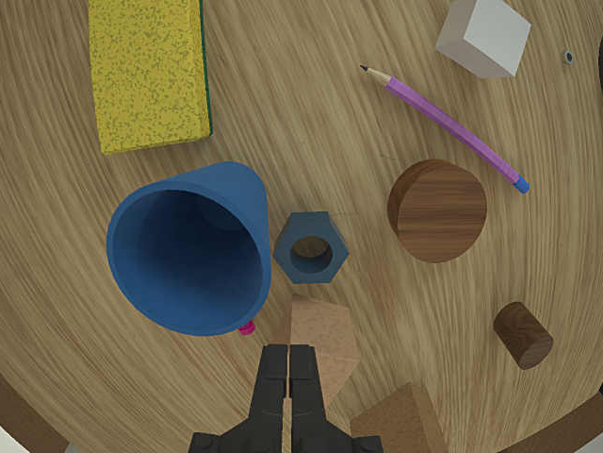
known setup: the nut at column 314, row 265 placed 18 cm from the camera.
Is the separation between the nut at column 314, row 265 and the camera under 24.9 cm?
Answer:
Yes
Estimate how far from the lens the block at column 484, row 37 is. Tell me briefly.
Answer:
11 cm.
